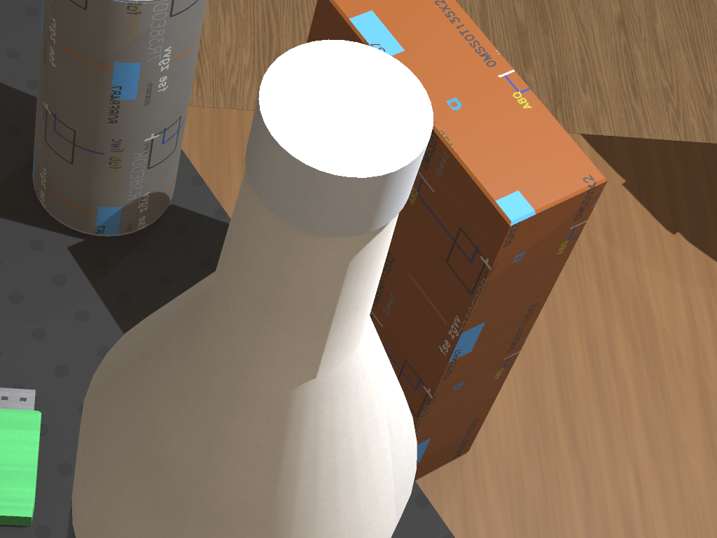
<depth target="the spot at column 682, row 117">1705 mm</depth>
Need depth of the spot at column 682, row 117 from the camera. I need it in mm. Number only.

1705

